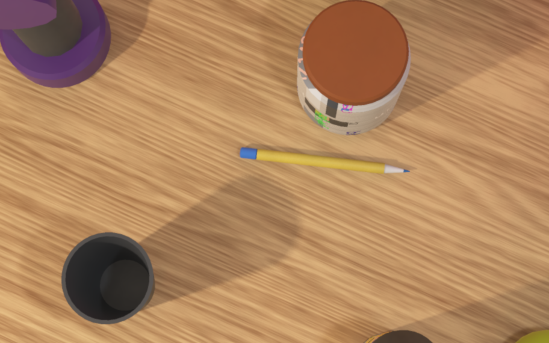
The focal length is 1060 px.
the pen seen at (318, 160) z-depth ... 88 cm
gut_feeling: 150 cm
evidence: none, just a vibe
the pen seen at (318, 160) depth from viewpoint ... 88 cm
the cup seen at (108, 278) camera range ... 87.1 cm
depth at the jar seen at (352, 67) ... 78.7 cm
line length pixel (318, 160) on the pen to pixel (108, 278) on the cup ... 19.9 cm
